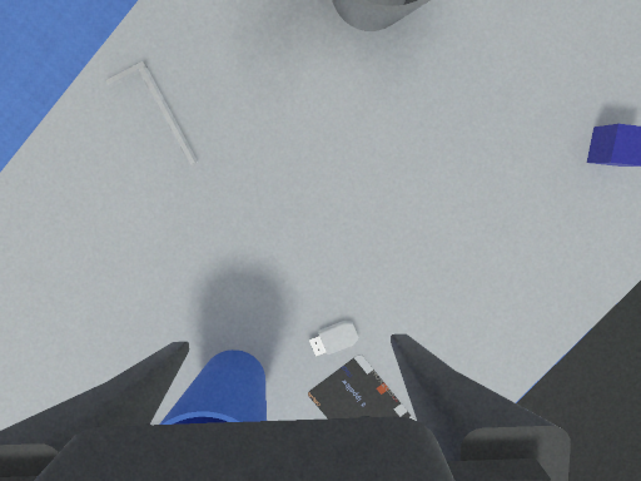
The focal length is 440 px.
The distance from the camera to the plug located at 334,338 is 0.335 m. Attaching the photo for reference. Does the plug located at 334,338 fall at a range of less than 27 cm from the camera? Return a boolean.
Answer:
False
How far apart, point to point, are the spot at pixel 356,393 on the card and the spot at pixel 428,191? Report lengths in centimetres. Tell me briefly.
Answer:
I get 16.9 cm.
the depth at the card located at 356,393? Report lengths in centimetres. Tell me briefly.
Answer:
The camera is 35 cm from the card located at 356,393.
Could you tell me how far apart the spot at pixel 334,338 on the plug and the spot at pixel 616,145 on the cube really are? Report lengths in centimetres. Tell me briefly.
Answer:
It comes to 23.9 cm.
